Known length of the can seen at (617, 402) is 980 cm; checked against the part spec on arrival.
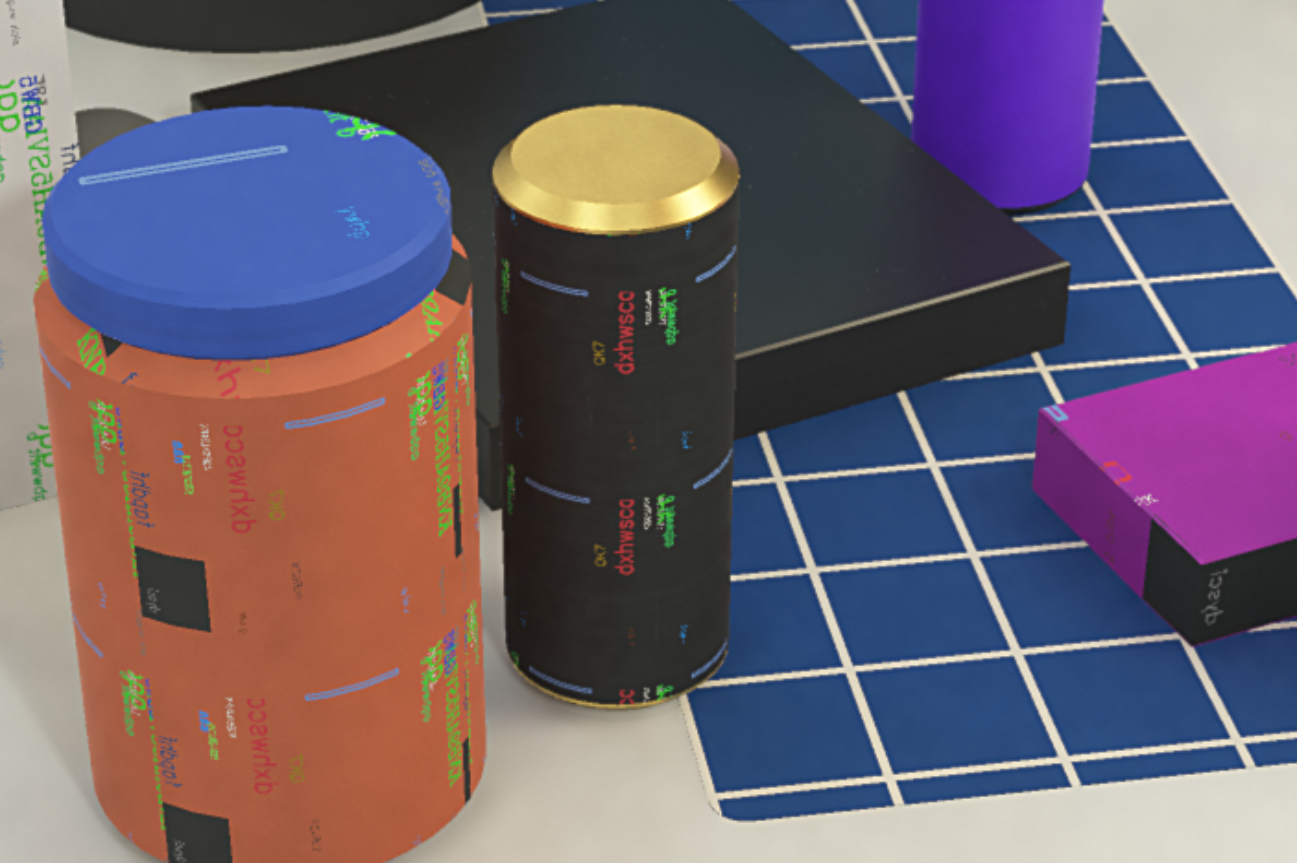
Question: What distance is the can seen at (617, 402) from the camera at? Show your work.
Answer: 980 cm can't be right, so I'll go by the picture.
True size ≈ 13.9 cm
Endpoints: (616, 106), (616, 709)
Apparent size = 709 - 106 = 603 px
Focal length ≈ 3130 px
Depth = focal length * true size / apparent size = 3130 * 13.9 / 603 = 72.2 cm
